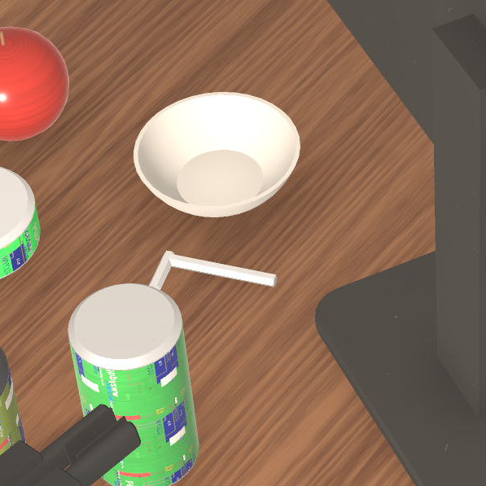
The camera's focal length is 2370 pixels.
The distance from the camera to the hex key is 1.54 m.
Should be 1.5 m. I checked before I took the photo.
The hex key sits 1.5 m from the camera.
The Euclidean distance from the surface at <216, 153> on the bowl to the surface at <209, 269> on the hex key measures 0.11 m.
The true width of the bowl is 0.11 m.
